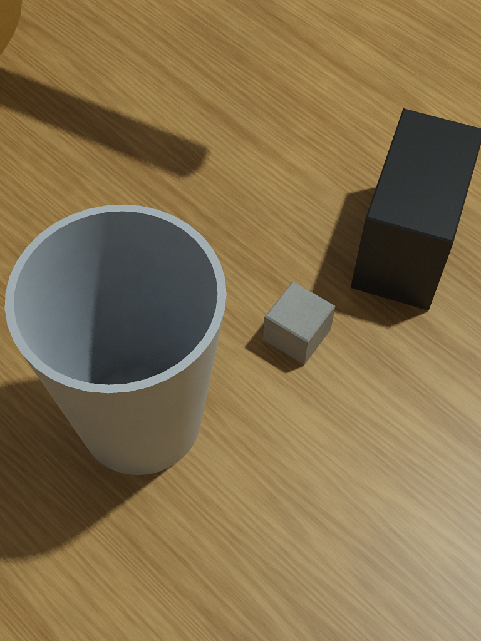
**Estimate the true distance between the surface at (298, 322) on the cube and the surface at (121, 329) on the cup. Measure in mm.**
76 millimetres

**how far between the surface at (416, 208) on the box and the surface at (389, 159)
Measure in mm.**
28 millimetres

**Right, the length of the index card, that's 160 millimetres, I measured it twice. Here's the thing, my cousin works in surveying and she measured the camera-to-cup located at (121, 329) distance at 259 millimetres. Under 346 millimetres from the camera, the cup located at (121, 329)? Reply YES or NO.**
YES

